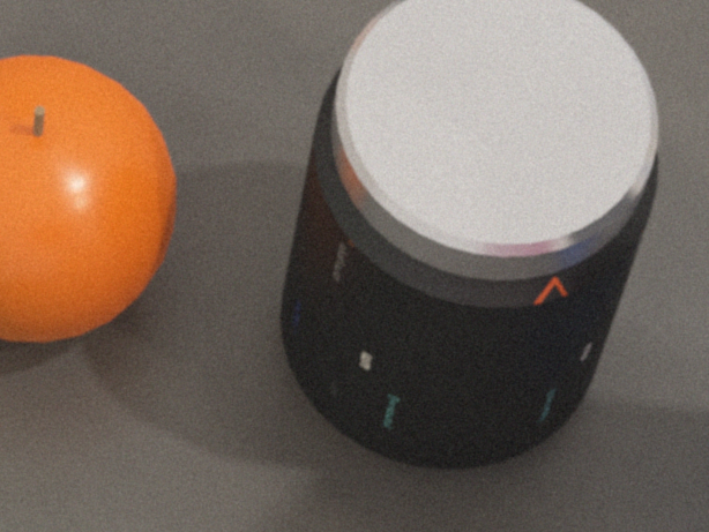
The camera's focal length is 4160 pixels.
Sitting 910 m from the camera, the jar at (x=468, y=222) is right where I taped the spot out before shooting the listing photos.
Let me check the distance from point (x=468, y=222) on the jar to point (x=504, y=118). 28 mm
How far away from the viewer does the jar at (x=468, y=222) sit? 910 m can't be right. It looks like about 911 mm.
